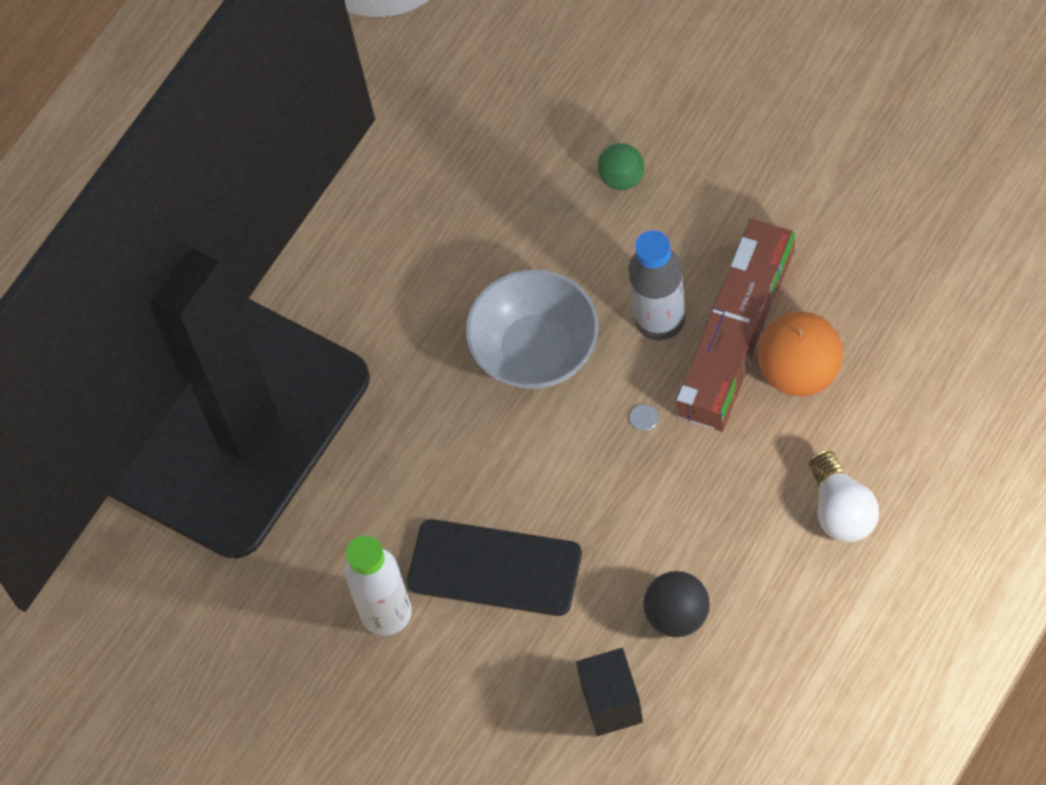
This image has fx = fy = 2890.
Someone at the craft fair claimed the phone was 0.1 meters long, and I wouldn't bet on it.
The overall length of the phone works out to 0.14 meters.
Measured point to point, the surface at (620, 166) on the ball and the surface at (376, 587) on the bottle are 0.48 meters apart.
